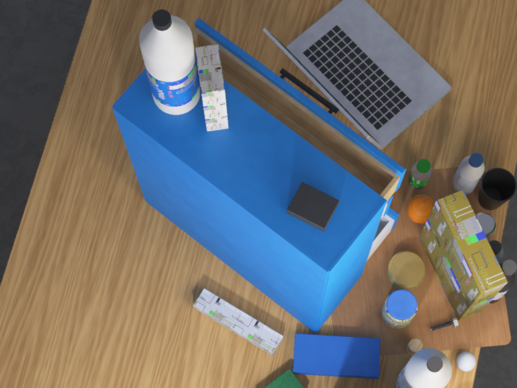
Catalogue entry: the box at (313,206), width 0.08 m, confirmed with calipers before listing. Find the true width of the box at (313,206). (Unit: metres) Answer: 0.08 m
